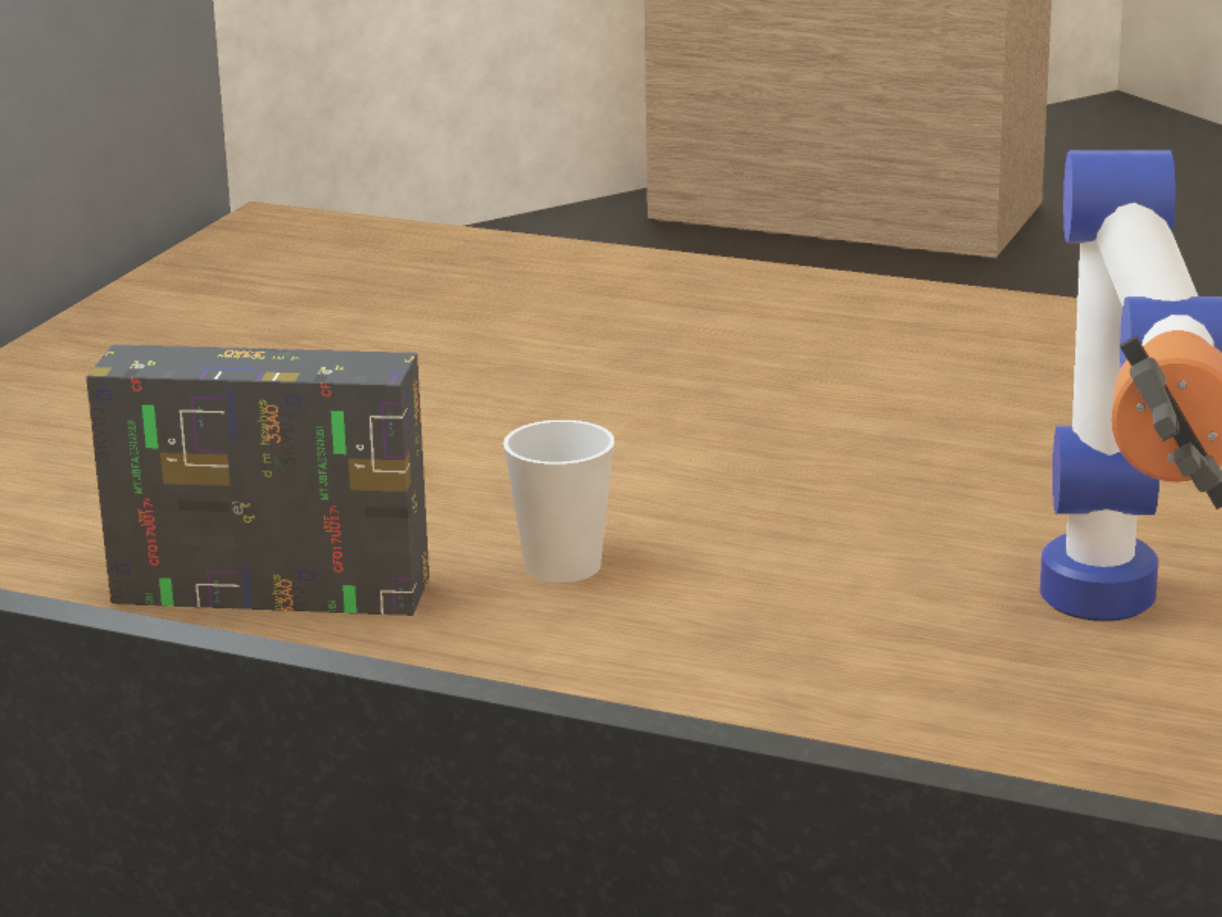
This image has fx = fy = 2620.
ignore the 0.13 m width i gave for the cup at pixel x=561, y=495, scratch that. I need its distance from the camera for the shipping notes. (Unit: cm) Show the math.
True span ≈ 6.5 cm
Endpoints: (514, 501), (607, 501)
Apparent span = 607 - 514 = 93 px
Depth = focal length * true span / apparent span = 2620 * 6.5 / 93 = 183.1 cm
